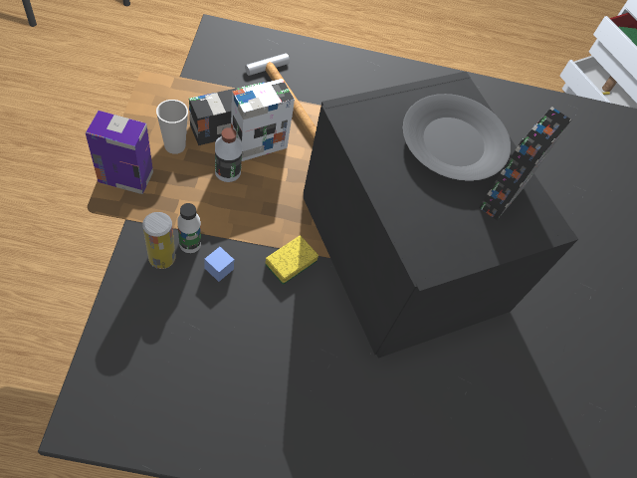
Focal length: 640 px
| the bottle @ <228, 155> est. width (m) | 0.05 |
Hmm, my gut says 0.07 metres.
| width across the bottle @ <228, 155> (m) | 0.05 |
